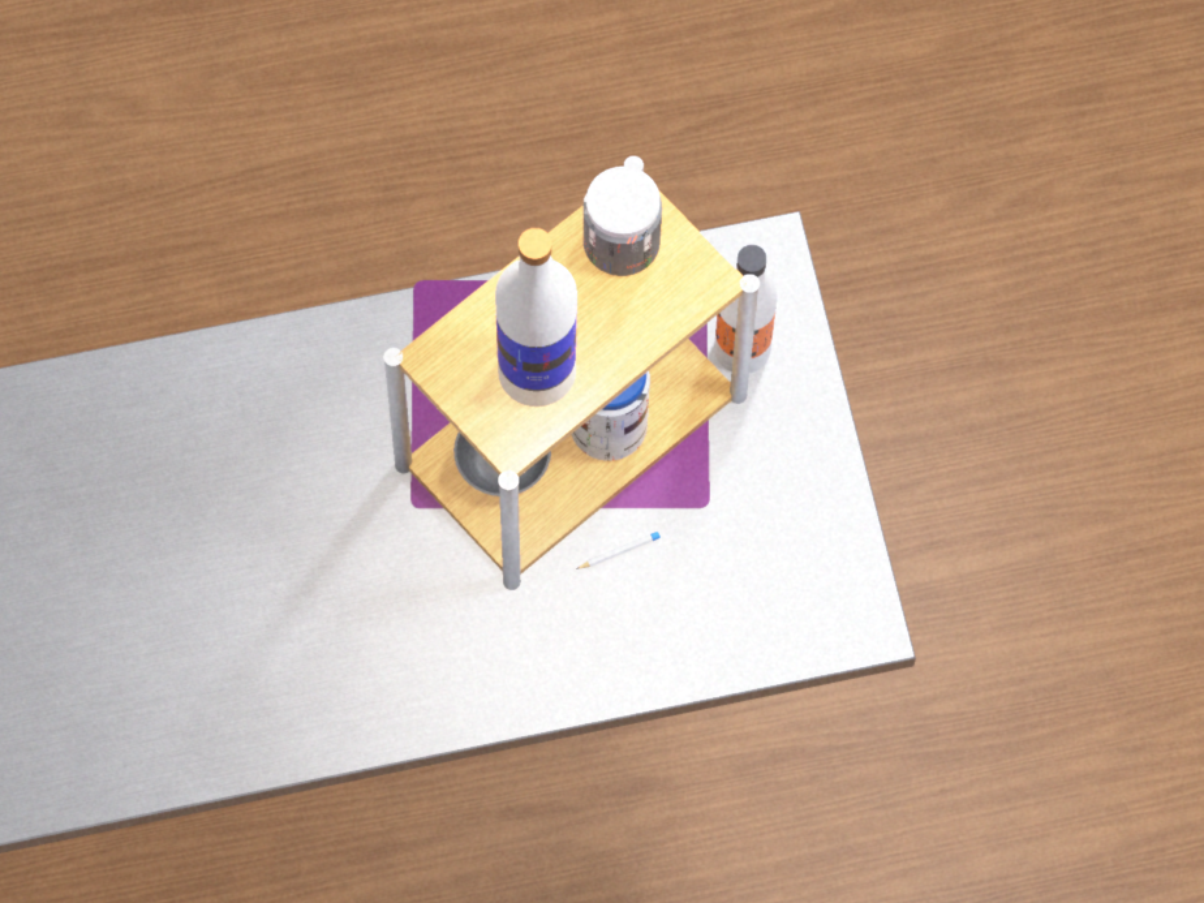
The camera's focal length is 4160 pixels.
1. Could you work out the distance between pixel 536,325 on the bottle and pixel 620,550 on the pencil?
Roughly 0.49m.
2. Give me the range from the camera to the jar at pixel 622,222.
Roughly 4m.
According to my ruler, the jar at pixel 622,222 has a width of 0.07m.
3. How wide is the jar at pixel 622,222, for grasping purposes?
0.07m.
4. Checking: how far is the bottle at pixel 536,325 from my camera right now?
Roughly 3.65m.
